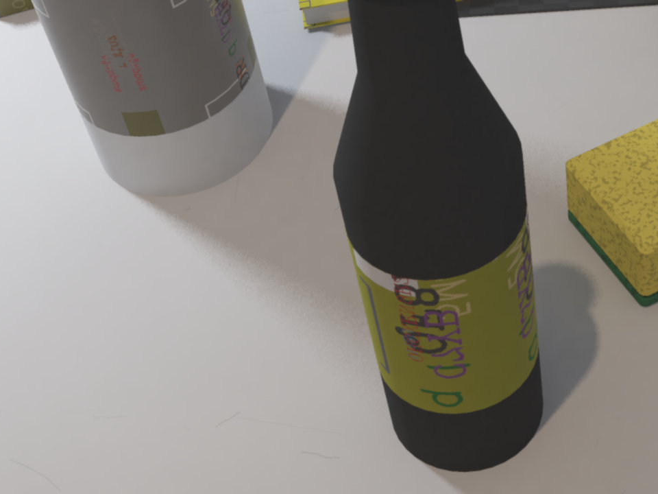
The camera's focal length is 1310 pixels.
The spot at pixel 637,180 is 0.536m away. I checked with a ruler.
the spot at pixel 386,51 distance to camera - 0.366m
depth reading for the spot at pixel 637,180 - 0.536m
